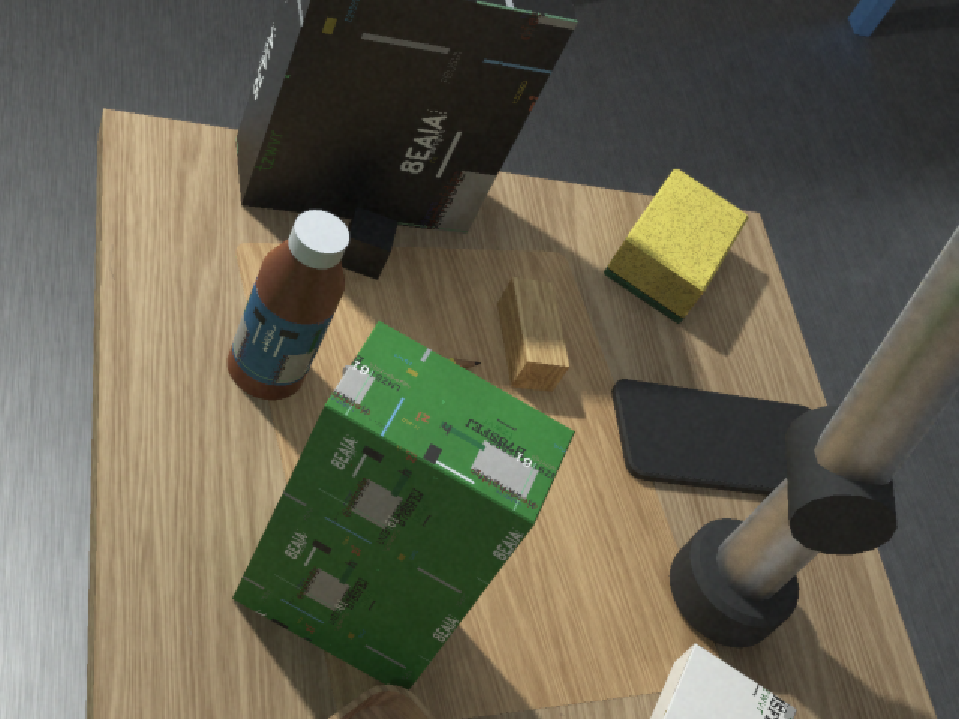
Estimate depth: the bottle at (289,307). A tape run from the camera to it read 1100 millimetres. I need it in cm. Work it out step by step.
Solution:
Depth = 110.0 cm (as stated)
There's nothing to calculate: the depth is 110.0 cm.
